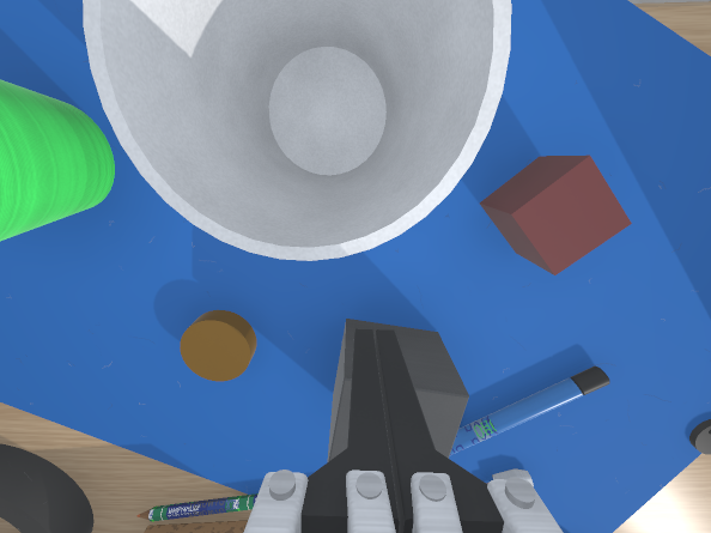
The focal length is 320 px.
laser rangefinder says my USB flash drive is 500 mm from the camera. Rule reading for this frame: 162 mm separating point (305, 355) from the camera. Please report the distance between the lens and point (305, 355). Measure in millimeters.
162 mm, going by the figure you gave.
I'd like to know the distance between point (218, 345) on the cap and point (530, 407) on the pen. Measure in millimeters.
Straight line: 156 mm.
